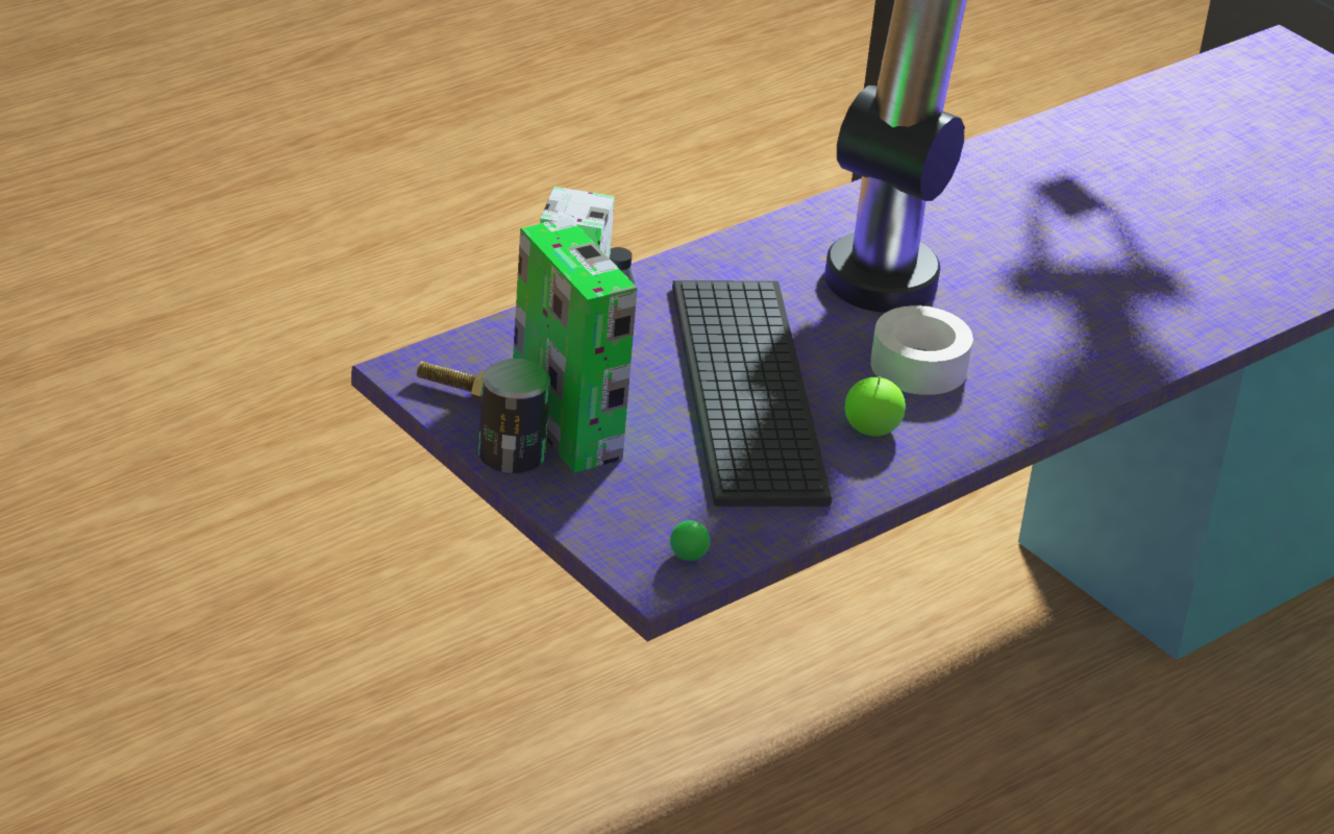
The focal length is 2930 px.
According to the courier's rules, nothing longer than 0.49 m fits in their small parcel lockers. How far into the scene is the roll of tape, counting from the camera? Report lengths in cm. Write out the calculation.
Actual size ≈ 11.2 cm
Opposite edges: (874, 343), (969, 357)
Apparent size = √((969 − 874)² + (357 − 343)²) = 96 px
Distance = focal length × actual size / apparent size = 2930 × 11.2 / 96 = 341.8 cm
